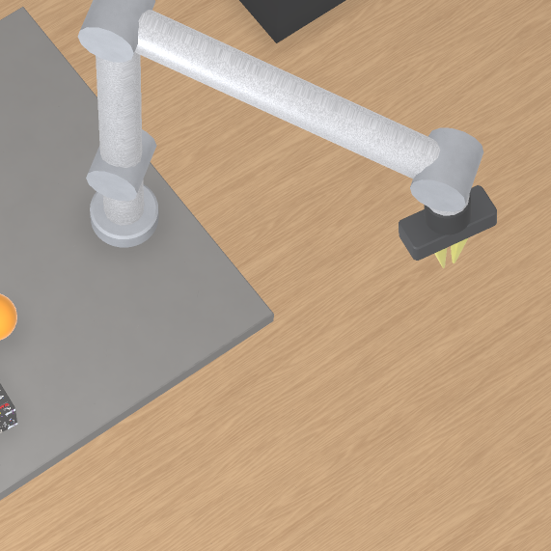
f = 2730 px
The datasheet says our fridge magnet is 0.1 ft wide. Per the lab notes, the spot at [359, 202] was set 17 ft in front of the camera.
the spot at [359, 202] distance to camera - 17 ft
